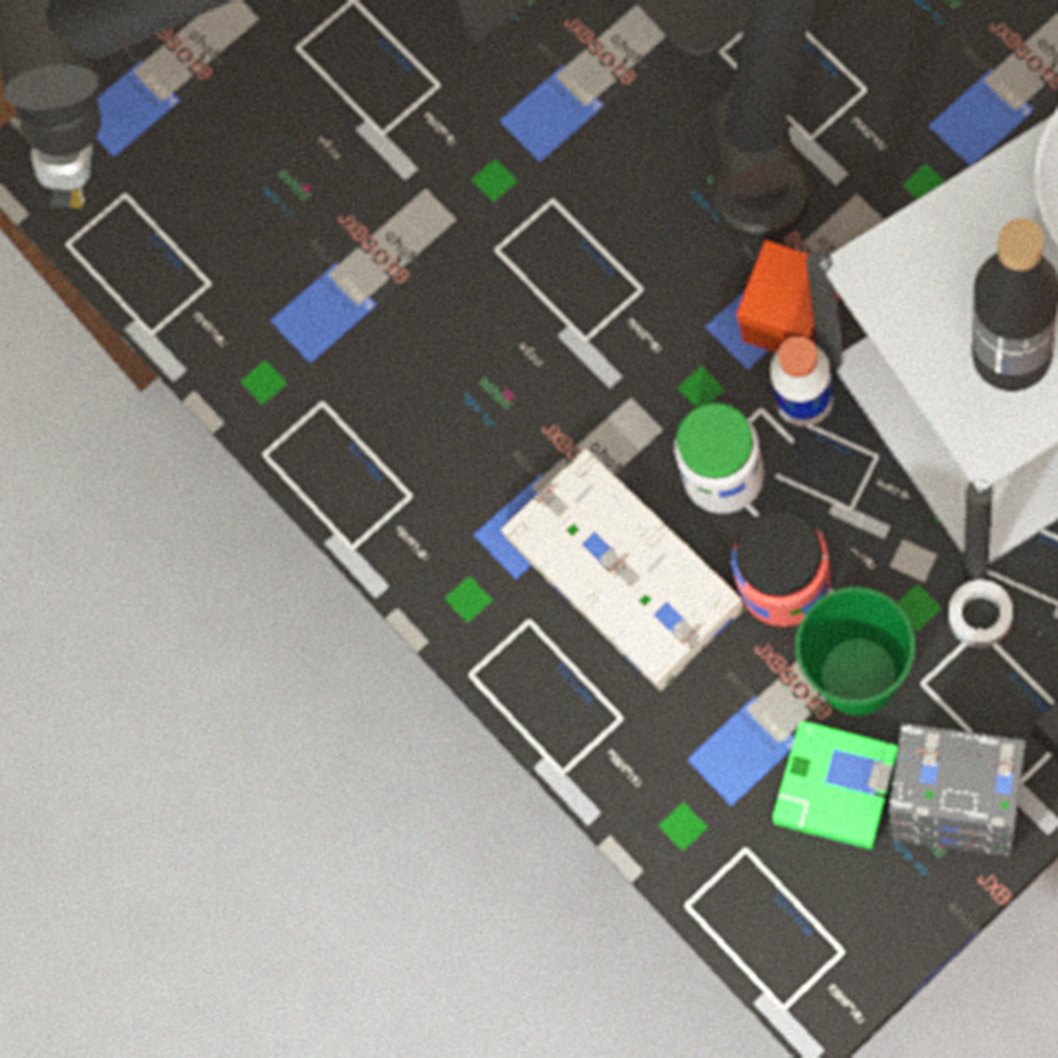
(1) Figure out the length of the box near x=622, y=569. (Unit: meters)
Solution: about 0.18 metres
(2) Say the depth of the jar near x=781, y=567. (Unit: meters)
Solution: about 2.22 metres
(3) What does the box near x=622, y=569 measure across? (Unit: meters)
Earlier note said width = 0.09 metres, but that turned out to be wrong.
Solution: about 0.1 metres
